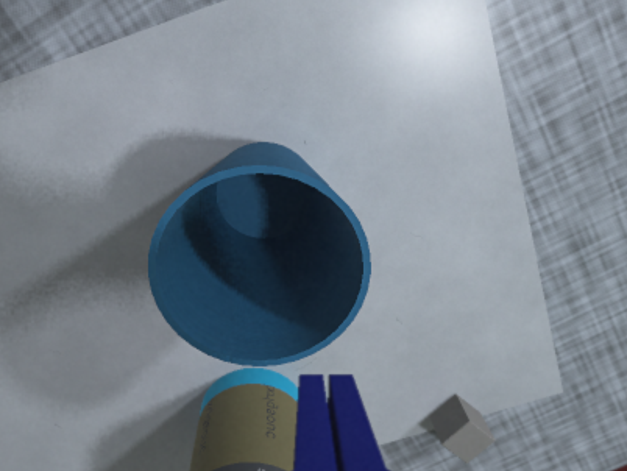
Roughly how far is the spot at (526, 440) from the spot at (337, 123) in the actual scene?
268 millimetres
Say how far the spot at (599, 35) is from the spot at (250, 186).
206 millimetres
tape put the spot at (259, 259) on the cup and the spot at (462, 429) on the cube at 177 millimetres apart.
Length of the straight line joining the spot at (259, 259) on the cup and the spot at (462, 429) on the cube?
177 millimetres
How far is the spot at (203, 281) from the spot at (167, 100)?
103 millimetres
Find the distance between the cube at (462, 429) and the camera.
329 millimetres
